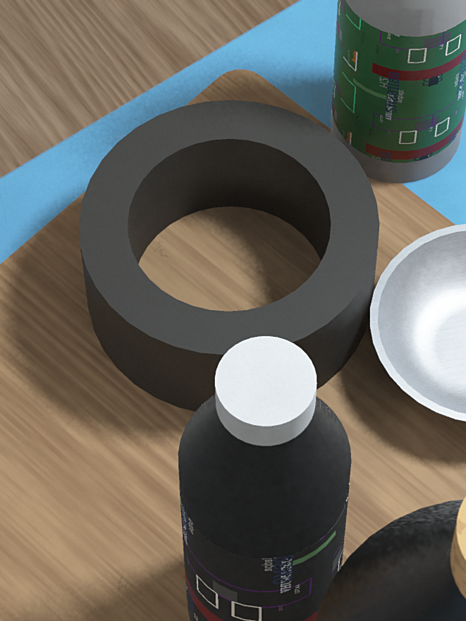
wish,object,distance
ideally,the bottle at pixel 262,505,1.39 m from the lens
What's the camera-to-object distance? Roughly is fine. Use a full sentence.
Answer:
Measured from the camera, the bottle at pixel 262,505 is 0.66 m away.
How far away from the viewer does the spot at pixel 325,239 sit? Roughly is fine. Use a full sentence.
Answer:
The scene depth at the spot at pixel 325,239 is 0.83 m.
